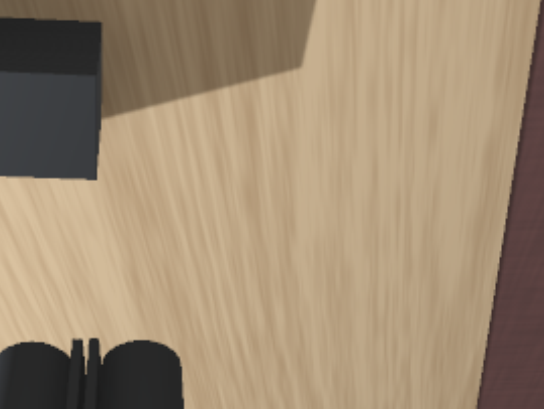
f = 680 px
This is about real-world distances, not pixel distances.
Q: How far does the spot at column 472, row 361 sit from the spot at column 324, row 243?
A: 14.8cm
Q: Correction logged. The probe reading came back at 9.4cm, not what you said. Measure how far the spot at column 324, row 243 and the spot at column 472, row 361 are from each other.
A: 9.4cm
